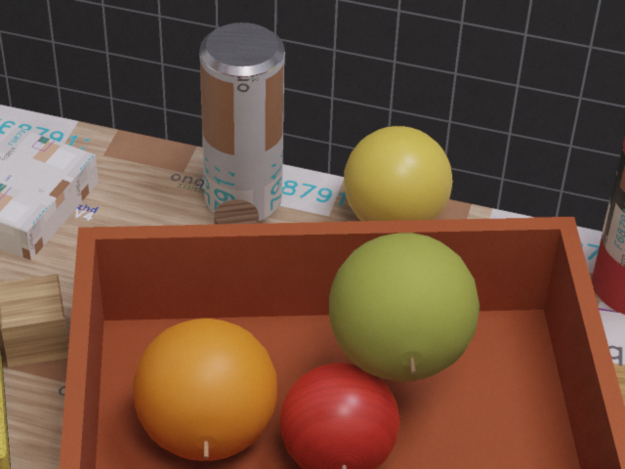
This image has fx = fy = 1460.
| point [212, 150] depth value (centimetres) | 94.8 |
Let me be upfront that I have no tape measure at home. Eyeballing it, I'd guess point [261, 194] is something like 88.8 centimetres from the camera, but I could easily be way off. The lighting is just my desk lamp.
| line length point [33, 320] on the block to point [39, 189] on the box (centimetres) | 12.7 |
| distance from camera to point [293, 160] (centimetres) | 144.9 |
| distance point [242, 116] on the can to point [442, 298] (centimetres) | 21 |
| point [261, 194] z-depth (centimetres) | 96.9 |
